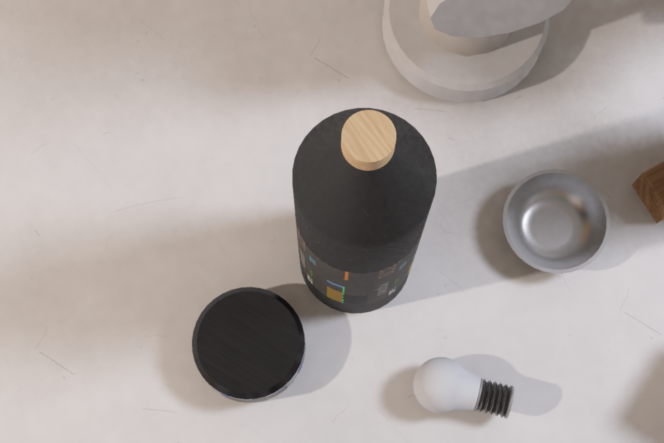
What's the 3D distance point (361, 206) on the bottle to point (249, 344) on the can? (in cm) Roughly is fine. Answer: 25 cm
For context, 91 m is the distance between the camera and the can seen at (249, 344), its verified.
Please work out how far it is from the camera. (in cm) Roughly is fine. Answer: 91 m can't be right. It looks like about 91 cm.
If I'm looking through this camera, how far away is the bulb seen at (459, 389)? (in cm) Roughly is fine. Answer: 90 cm
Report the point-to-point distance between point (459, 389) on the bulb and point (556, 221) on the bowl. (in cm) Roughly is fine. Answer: 16 cm
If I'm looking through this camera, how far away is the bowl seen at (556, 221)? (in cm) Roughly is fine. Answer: 97 cm
